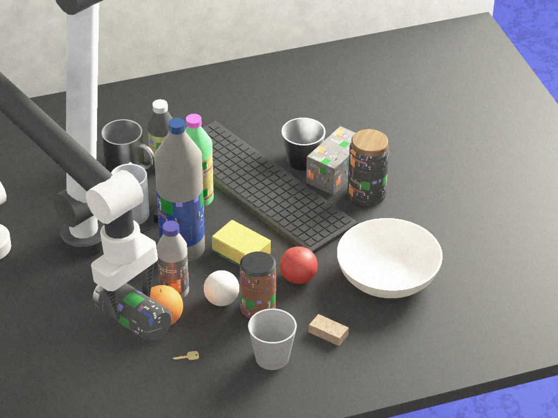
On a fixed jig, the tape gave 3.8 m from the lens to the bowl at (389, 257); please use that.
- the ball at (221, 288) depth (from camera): 3.6 m.
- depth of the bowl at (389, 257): 3.8 m.
